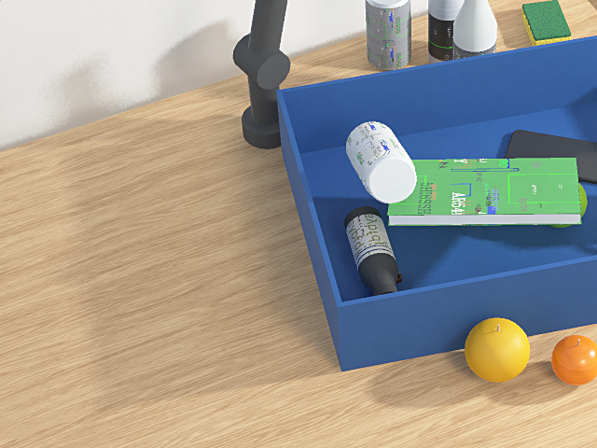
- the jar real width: 0.07m
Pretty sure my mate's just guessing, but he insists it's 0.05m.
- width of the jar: 0.07m
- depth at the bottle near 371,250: 1.93m
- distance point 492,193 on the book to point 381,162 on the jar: 0.15m
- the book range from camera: 1.91m
